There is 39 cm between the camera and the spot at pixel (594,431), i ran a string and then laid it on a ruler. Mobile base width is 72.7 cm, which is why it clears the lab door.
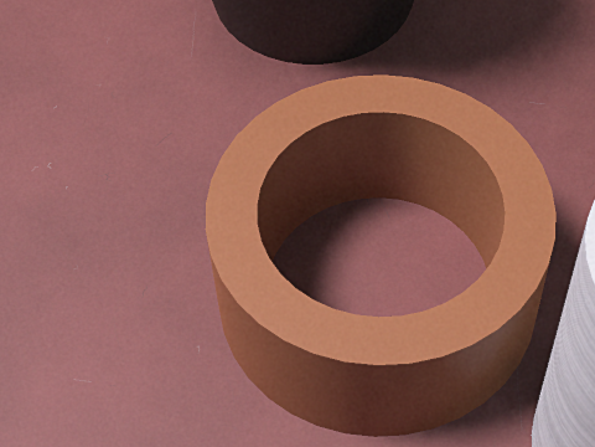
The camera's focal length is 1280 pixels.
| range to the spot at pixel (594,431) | 39 cm |
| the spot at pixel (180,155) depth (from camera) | 54.1 cm |
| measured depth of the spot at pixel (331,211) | 52.2 cm |
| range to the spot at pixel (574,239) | 51.1 cm |
